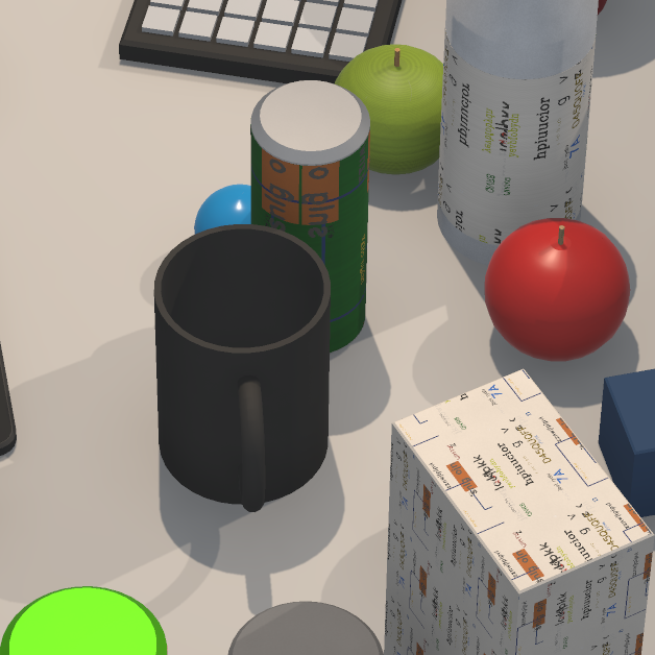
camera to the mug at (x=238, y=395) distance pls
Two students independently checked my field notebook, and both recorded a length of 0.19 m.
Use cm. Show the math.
Physical span ≈ 12.5 cm
Opposite edges: (242, 224), (242, 504)
Span in pixels = 504 − 224 = 280 px
Focal length ≈ 3850 px
Distance from the camera = focal length × physical span ÷ span in pixels = 3850 × 12.5 ÷ 280 = 171.9 cm
